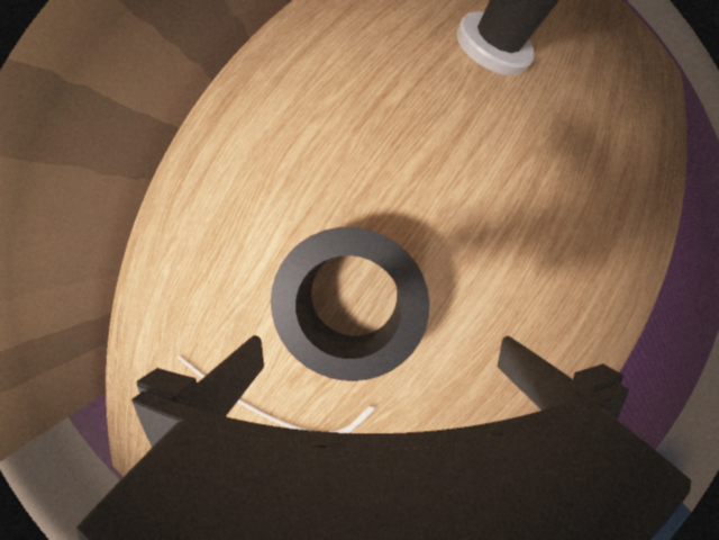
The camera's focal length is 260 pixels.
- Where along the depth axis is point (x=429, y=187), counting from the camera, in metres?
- 0.209 m
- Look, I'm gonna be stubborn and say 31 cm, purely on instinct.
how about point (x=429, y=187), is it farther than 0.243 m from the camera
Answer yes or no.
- No
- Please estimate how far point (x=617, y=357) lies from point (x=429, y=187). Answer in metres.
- 0.357 m
